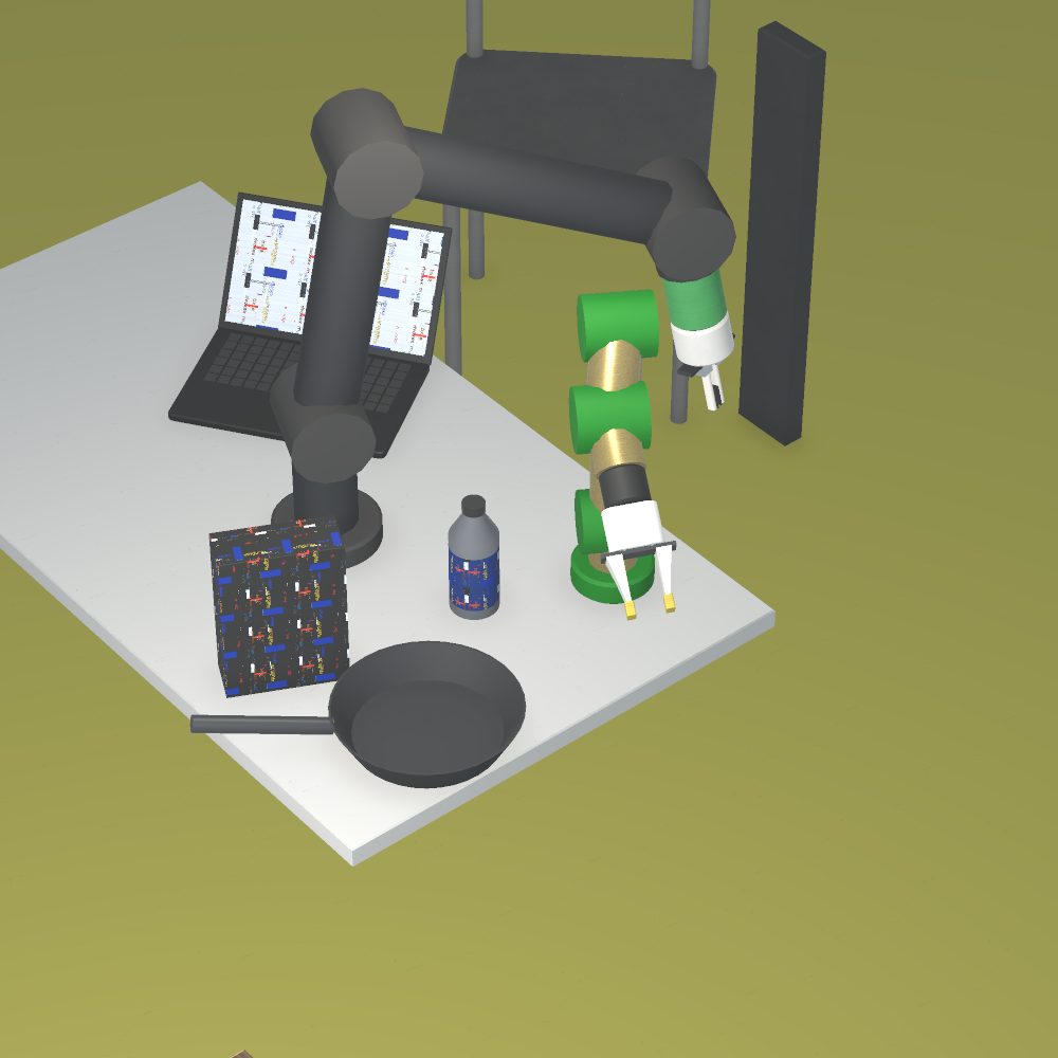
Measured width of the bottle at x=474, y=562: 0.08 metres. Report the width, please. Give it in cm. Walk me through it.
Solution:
Actual span = 8.0 cm (your figure)
No estimate is needed, so the answer is 8.0 cm.
